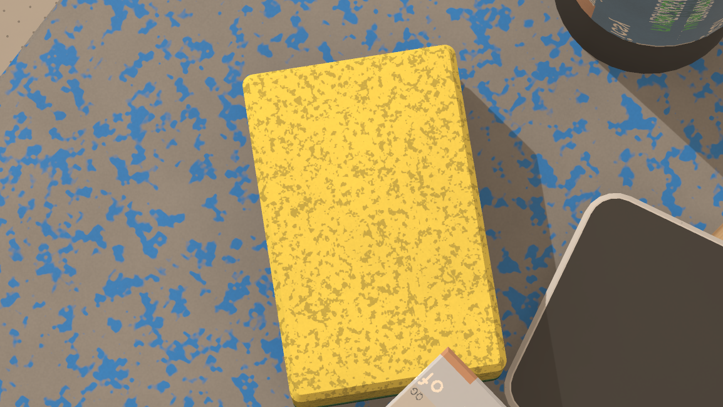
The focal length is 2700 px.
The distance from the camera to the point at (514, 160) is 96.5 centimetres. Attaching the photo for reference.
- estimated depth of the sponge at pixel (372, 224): 92.3 centimetres
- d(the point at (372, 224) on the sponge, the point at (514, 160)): 7 centimetres
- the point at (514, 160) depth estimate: 96.5 centimetres
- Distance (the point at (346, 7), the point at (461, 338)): 13.5 centimetres
